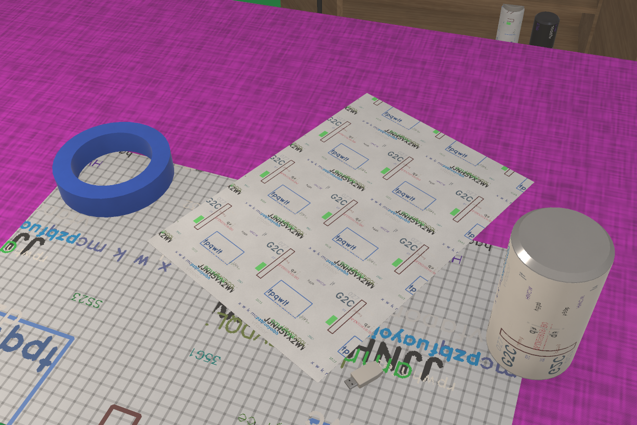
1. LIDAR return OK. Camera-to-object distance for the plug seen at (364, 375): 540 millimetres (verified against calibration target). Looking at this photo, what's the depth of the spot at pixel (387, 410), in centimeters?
Approx. 52.6 centimeters.
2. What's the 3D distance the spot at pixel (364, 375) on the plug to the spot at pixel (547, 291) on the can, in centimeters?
Approx. 15.2 centimeters.
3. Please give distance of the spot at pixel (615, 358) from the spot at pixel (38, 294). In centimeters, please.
Approx. 46.5 centimeters.
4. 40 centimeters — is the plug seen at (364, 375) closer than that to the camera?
No.
